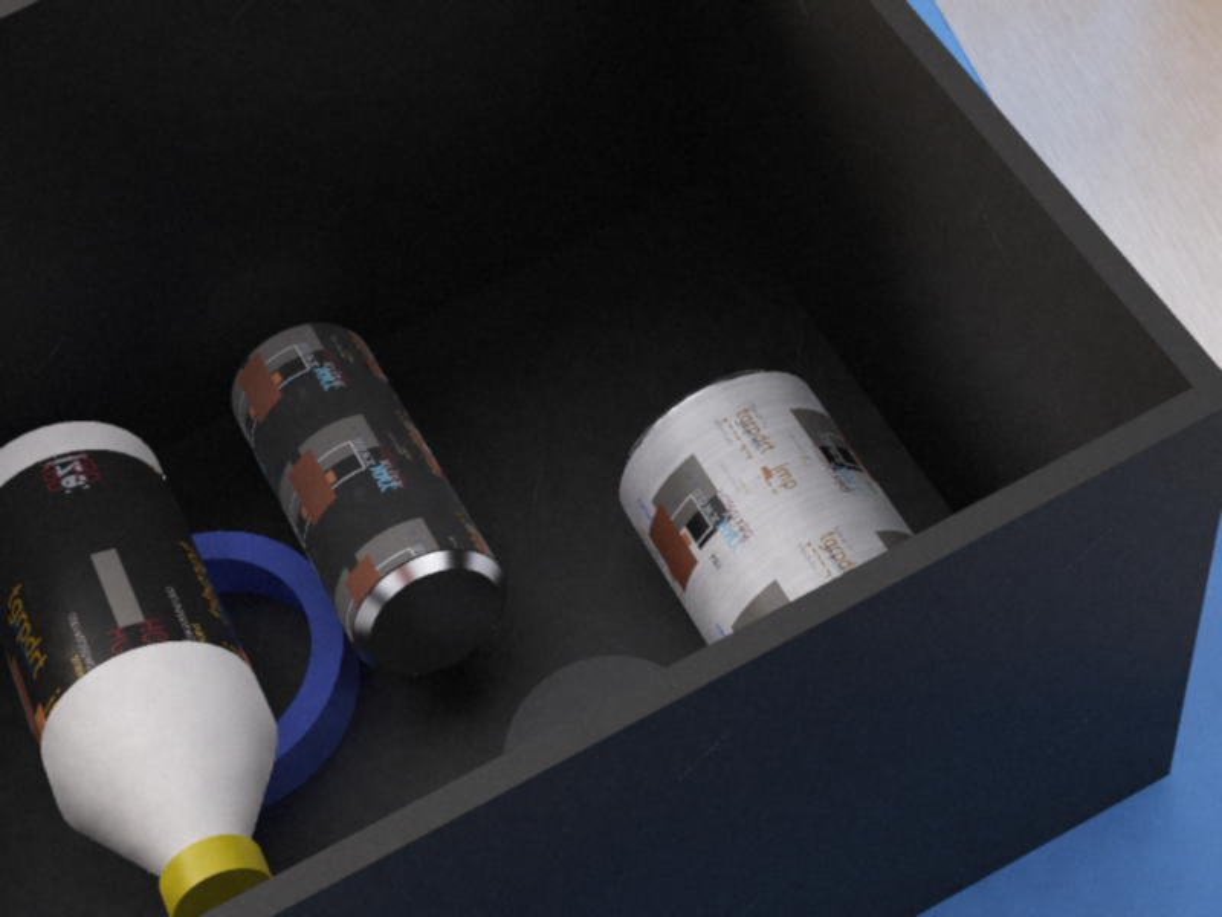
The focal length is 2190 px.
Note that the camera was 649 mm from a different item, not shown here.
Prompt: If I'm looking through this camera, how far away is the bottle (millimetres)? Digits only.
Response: 639

